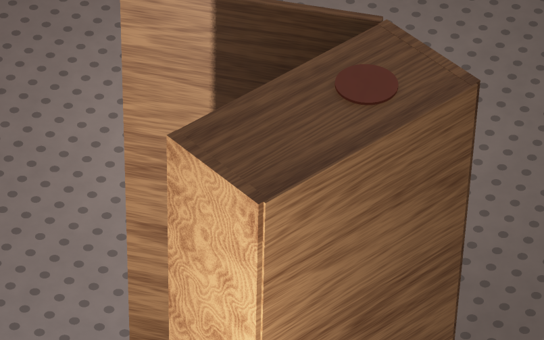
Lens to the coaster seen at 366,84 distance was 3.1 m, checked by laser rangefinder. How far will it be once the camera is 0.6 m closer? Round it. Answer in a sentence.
It works out to 2.5 m.
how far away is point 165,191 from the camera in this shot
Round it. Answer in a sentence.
The distance between the lens and point 165,191 is 3.5 m.
